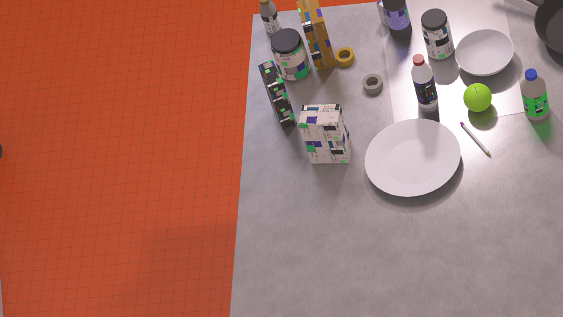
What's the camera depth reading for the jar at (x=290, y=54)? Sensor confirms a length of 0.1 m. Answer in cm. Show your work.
Actual span: about 10.0 cm (your figure)
Opposite edges: (281, 29), (298, 79)
Span in the image = sqrt((298 - 281)^2 + (79 - 29)^2) = 53 px
Focal length: about 1950 px
Distance from the camera = focal length * actual span / span in the image = 1950 * 10.0 / 53 = 367.9 cm
